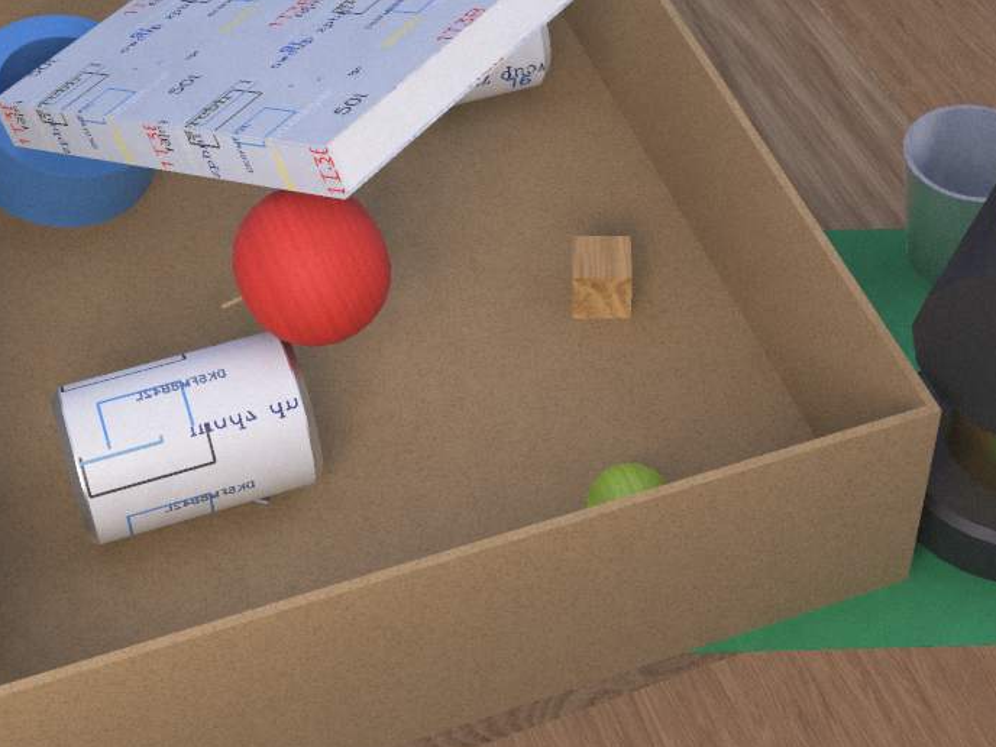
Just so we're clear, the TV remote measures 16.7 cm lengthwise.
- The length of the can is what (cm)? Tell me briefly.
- Along its longest axis, the can measures 10.9 cm.
